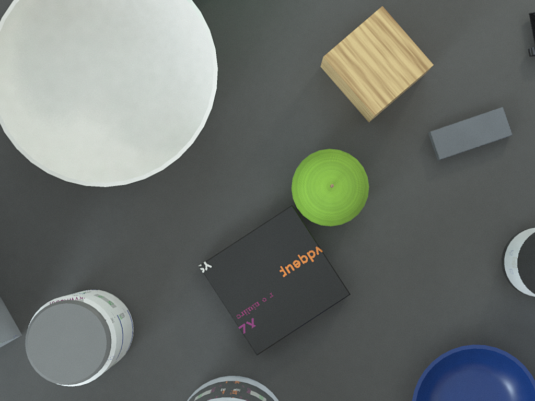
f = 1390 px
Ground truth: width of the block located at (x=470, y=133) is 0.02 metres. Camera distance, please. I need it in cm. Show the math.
Actual size: about 2.0 cm (your figure)
Endpoints: (465, 120), (475, 148)
Size in the image = sqrt((475 - 465)^2 + (148 - 120)^2) = 30 px
Depth = focal length * actual size / size in the image = 1390 * 2.0 / 30 = 92.7 cm
